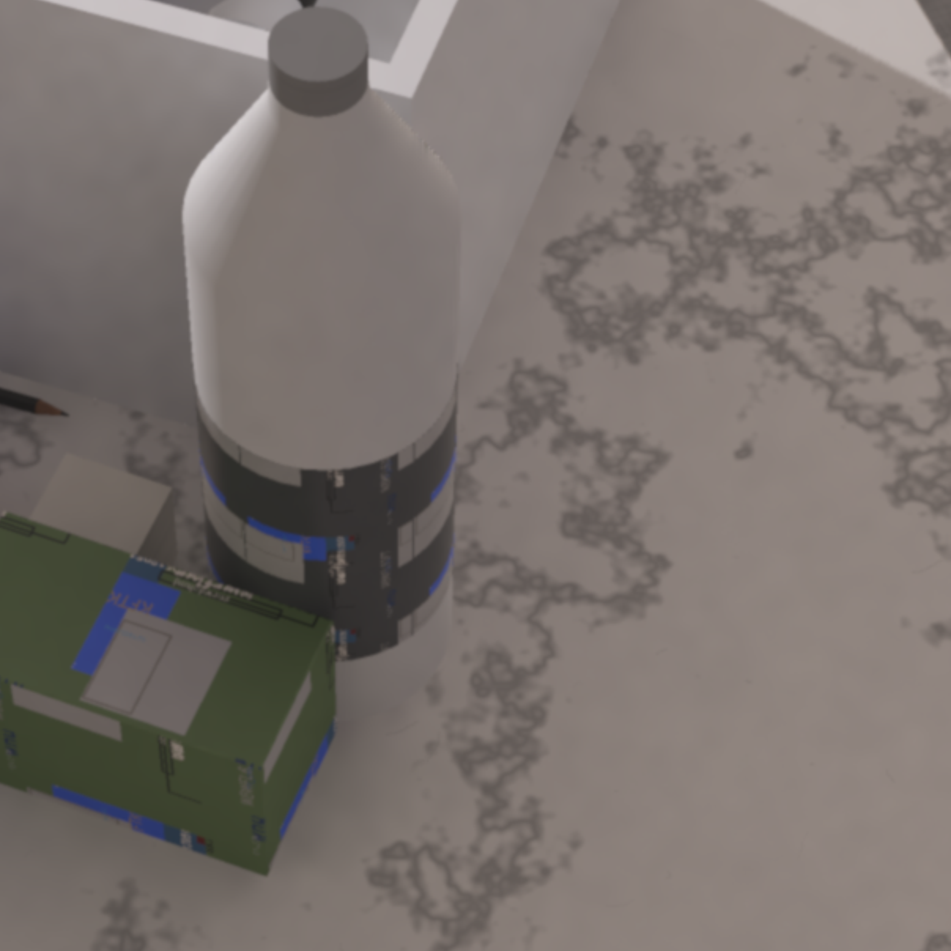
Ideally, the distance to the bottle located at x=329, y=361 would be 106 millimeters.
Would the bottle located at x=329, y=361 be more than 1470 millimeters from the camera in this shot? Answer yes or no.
no

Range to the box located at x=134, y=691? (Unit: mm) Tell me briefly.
Looks like 1250 millimeters.

